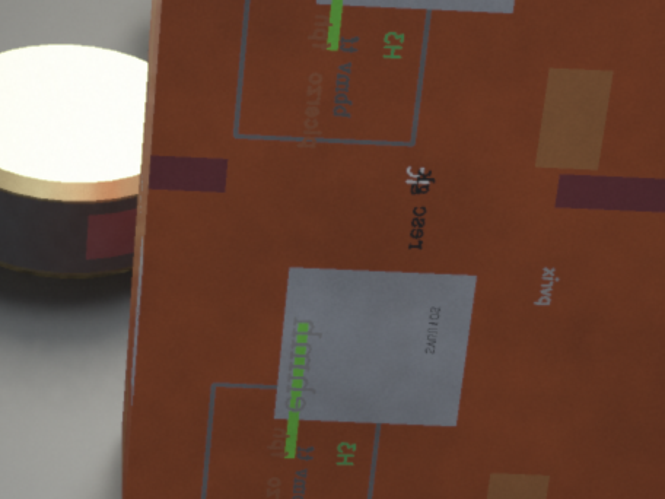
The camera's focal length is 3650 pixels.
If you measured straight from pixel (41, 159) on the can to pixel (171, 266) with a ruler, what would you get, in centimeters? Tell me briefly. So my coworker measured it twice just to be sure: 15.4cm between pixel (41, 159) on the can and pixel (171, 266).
Straight line: 15.4cm.
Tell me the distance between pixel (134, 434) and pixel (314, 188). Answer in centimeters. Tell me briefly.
Straight line: 9.1cm.
